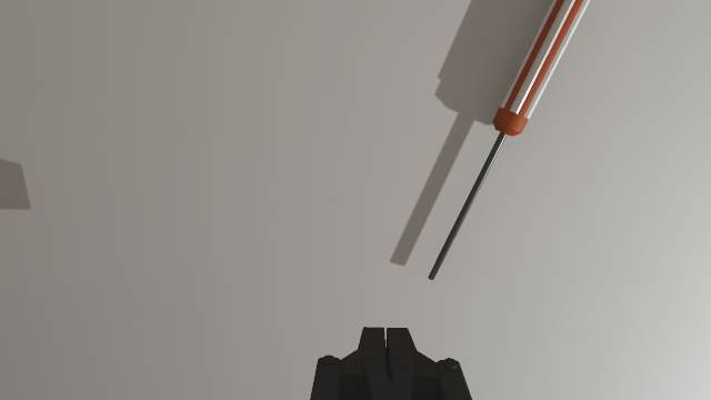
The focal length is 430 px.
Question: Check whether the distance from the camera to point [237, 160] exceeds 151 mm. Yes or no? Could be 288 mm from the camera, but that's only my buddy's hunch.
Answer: yes

